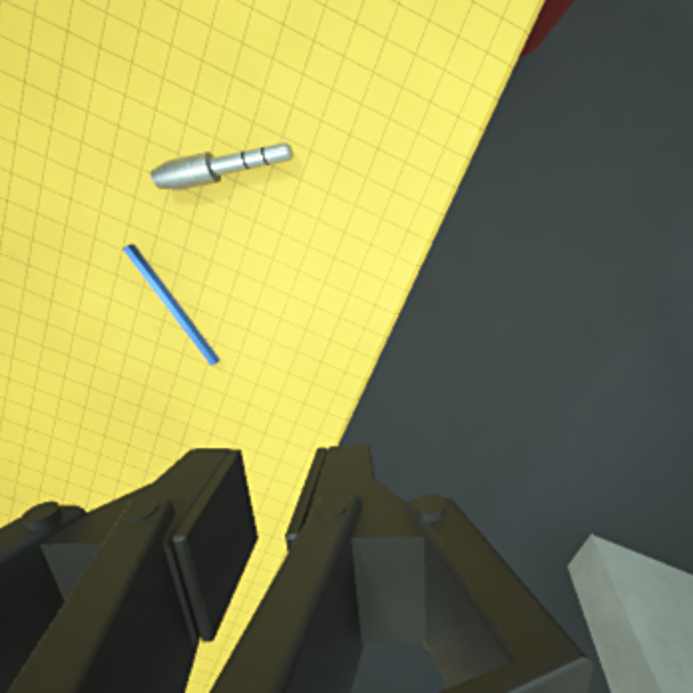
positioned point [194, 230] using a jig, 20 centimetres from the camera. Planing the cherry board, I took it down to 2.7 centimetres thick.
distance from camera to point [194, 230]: 20 centimetres
